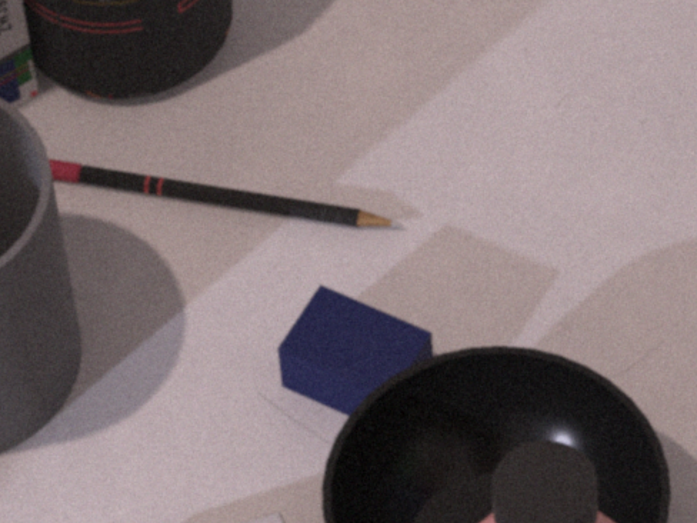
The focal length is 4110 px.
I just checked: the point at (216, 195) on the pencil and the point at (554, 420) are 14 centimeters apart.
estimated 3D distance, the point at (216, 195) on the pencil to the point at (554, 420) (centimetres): 14
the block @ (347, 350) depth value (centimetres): 122.8
